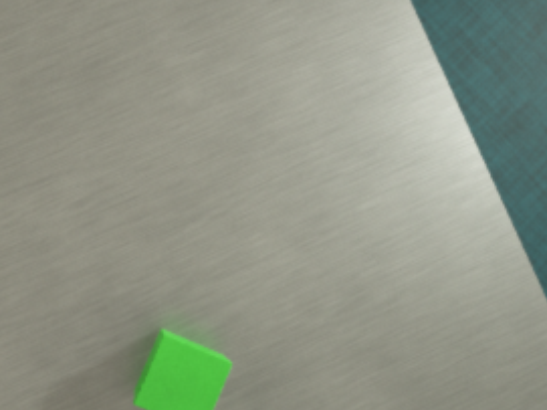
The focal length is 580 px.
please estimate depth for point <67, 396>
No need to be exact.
25cm

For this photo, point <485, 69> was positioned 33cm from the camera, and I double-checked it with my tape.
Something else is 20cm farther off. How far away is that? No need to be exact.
53cm

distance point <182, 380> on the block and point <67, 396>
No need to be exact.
6cm

